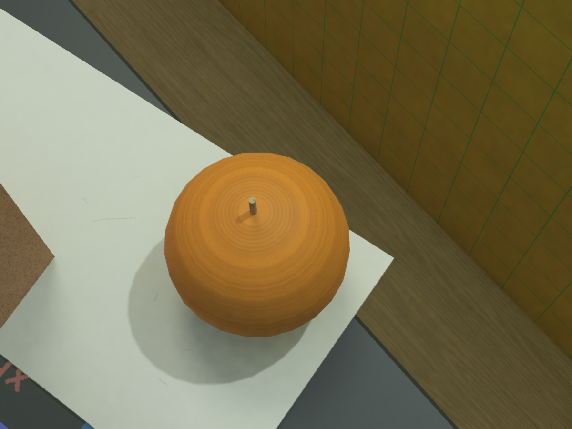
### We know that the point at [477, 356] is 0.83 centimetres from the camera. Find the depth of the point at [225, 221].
It's roughly 31 centimetres from the lens.

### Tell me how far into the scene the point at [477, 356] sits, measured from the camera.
About 105 centimetres, going by the photo. Is 0.83 centimetres a typo?

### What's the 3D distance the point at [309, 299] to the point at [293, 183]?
The distance is about 4 centimetres.

